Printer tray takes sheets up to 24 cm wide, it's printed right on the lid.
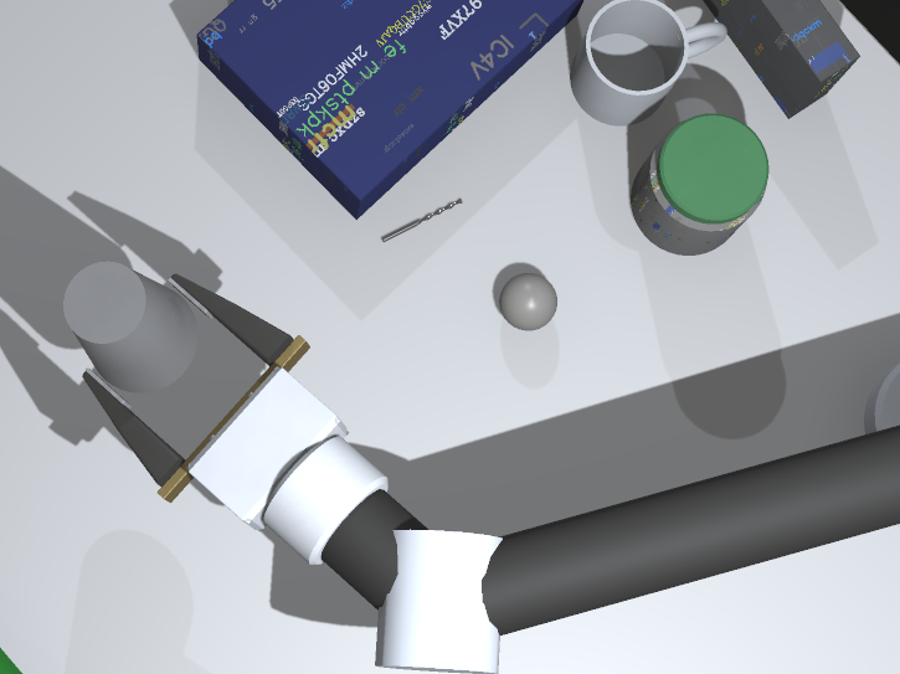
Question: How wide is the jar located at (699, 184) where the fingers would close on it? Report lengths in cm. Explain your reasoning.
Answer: Depth ≈ 142.4 cm
Opposite edges: (657, 144), (742, 224)
Span in the image = √((742 − 657)² + (224 − 144)²) = 117 px
Focal length ≈ 2160 px
Physical span = depth × span in the image / focal length = 142.4 × 117 / 2160 = 7.7 cm
